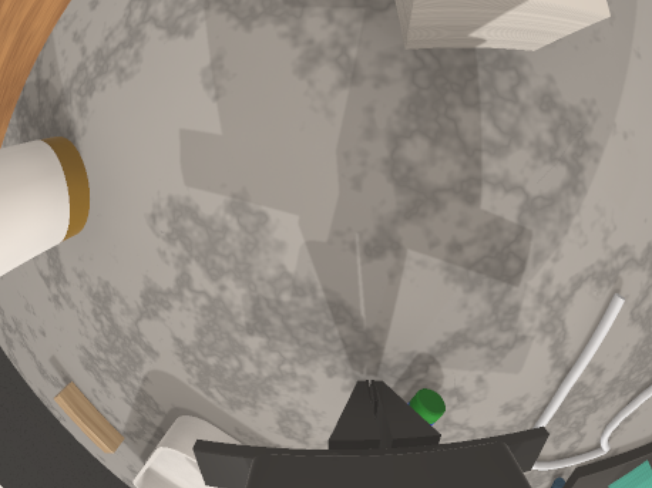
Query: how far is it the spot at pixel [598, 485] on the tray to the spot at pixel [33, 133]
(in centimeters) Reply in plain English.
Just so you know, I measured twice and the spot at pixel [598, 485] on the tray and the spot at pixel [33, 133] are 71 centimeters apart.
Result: Straight-line distance, the spot at pixel [598, 485] on the tray to the spot at pixel [33, 133]: 71 centimeters.
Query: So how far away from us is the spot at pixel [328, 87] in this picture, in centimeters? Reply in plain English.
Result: The spot at pixel [328, 87] sits 14.3 centimeters from the camera.
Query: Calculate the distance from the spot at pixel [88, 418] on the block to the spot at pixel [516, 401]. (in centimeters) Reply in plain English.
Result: Taking depth into account, the spot at pixel [88, 418] on the block and the spot at pixel [516, 401] are 49.6 centimeters apart.
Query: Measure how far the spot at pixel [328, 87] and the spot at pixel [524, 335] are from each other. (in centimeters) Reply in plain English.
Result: Measured point to point, the spot at pixel [328, 87] and the spot at pixel [524, 335] are 18.1 centimeters apart.
